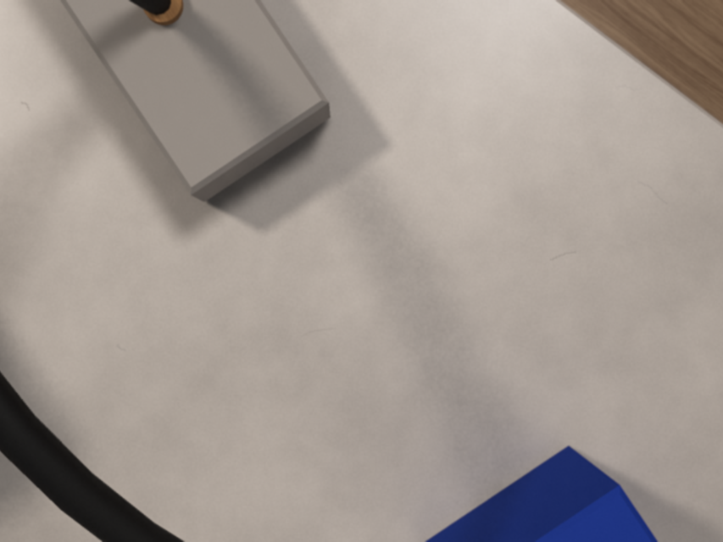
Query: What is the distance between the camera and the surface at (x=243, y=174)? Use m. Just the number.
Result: 0.401
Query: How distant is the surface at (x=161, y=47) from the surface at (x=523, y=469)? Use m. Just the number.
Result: 0.221
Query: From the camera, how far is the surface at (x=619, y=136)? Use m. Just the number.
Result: 0.41
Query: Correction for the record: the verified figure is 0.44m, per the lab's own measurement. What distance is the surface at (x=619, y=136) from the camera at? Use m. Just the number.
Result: 0.44
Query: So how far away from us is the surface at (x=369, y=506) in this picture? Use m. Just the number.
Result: 0.438
